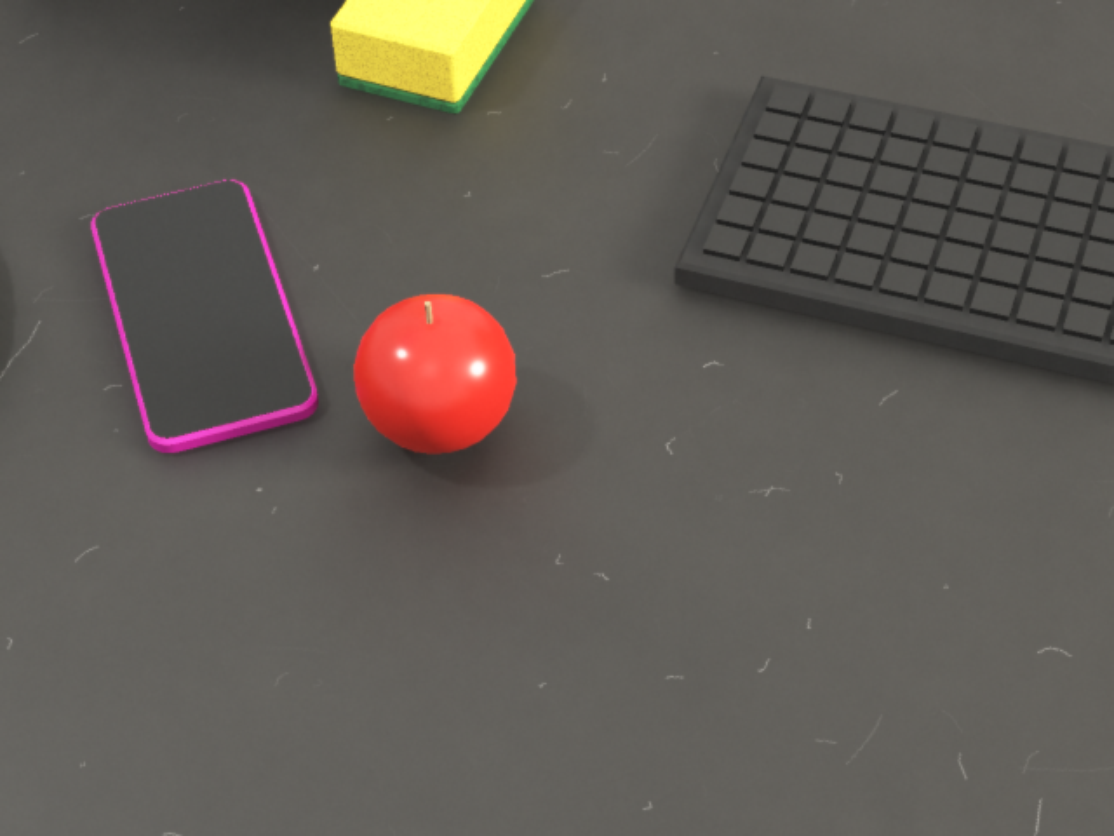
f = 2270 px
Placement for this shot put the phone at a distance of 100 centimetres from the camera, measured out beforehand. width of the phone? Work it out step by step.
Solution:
Distance = 100.0 cm (your figure)
Edge pixels: (120, 336), (283, 292)
Apparent size = √((283 - 120)² + (336 - 292)²) = 169 px
True size = distance · apparent size / focal length = 100.0 · 169 / 2270 = 7.4 cm
